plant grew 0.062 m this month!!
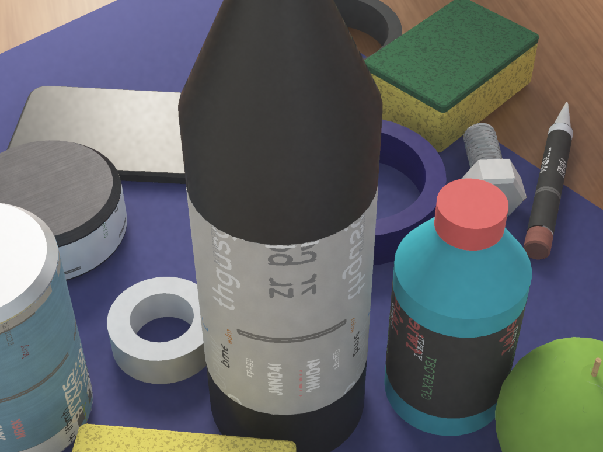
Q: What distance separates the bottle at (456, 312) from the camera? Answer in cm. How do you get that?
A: Real span ≈ 5.9 cm
Edge pixels: (391, 293), (522, 320)
Apparent span = √((522 − 391)² + (320 − 293)²) = 134 px
Focal length ≈ 1090 px
Distance from the camera = focal length × real span / apparent span = 1090 × 5.9 / 134 = 48.0 cm
